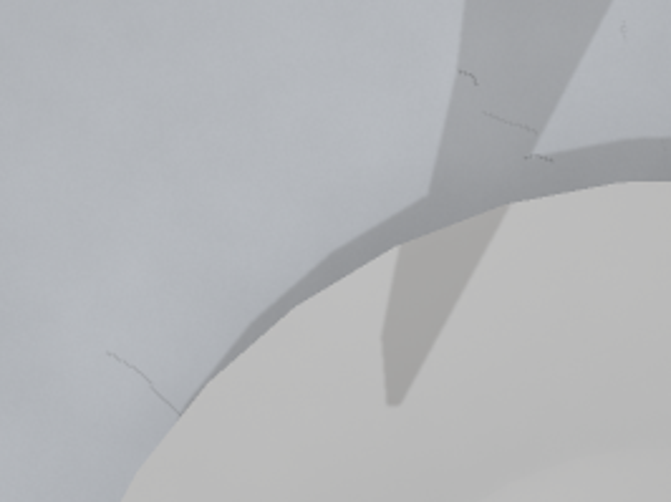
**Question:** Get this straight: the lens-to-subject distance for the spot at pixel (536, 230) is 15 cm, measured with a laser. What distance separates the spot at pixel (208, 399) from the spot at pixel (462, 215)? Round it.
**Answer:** It comes to 7 cm.

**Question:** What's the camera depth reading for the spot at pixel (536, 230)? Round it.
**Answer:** I'll go with the given 15 cm.

